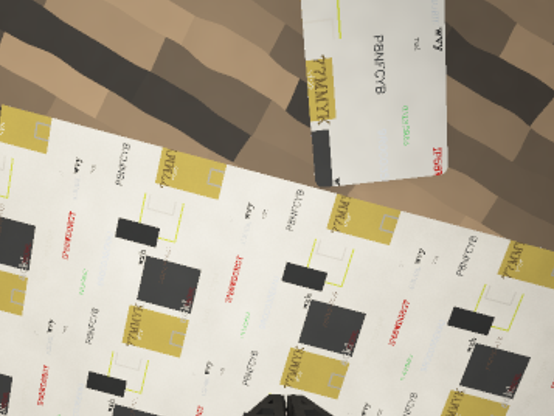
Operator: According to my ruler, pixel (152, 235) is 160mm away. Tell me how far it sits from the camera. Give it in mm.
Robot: According to the information above, 160mm.
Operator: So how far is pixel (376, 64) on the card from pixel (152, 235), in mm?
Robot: 91mm
